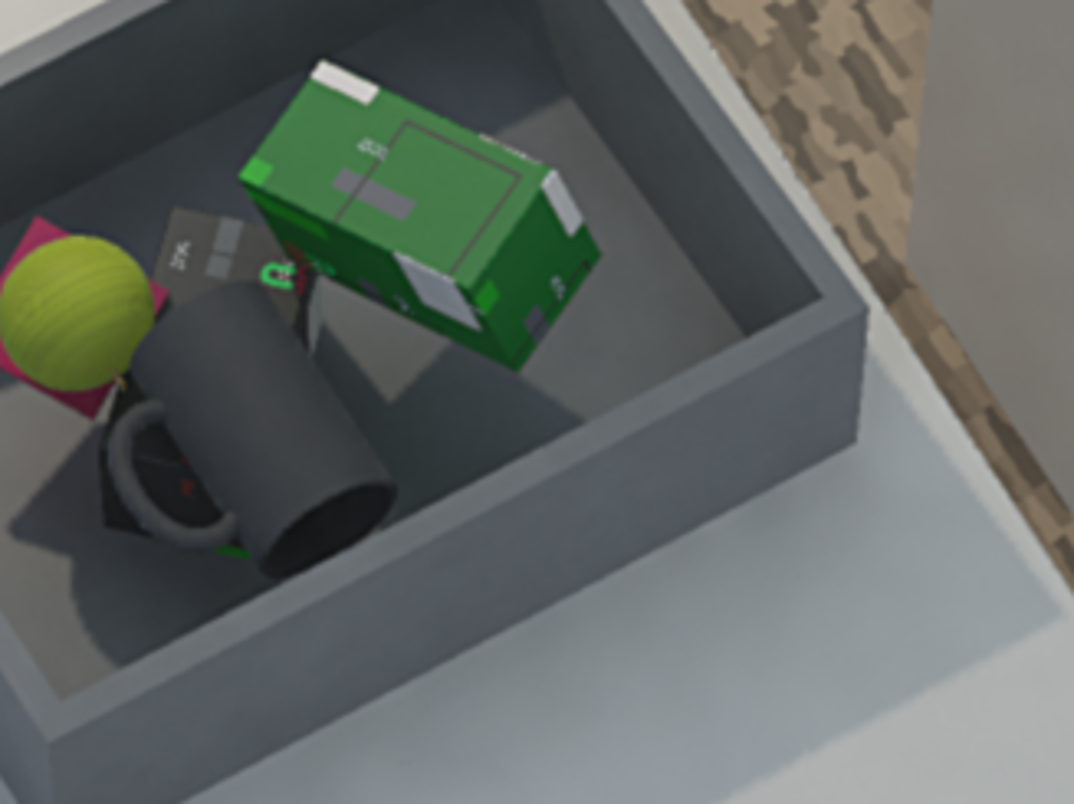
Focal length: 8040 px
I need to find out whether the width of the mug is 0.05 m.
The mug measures 0.1 m across.
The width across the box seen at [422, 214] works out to 0.08 m.
